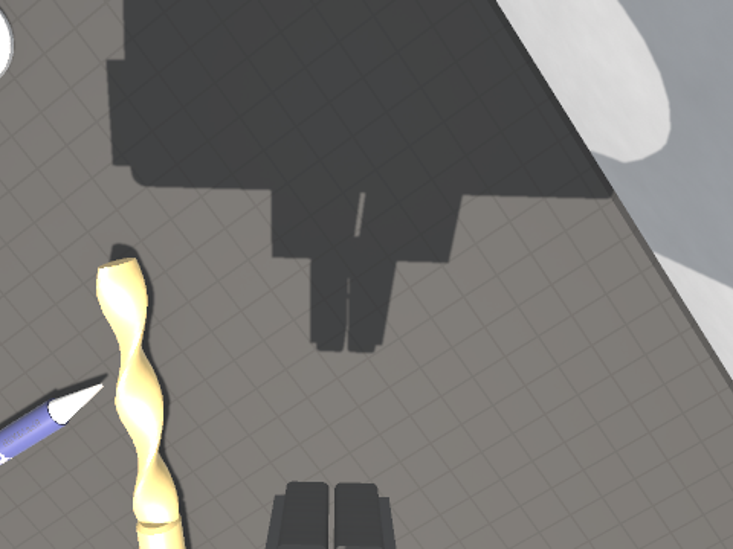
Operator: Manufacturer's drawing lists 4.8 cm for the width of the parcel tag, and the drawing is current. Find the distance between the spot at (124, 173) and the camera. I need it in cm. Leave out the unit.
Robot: 14.9
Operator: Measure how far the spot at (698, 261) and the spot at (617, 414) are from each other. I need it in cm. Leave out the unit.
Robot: 47.4
